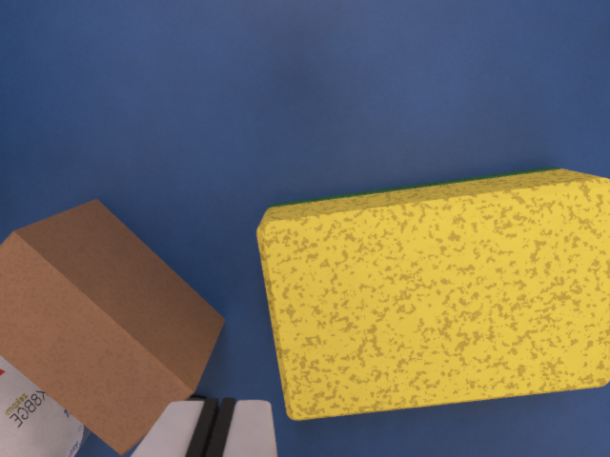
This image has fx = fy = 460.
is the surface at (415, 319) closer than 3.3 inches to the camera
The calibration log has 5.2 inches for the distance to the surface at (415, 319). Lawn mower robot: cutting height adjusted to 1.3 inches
no

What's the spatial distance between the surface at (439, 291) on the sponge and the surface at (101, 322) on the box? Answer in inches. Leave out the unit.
3.6

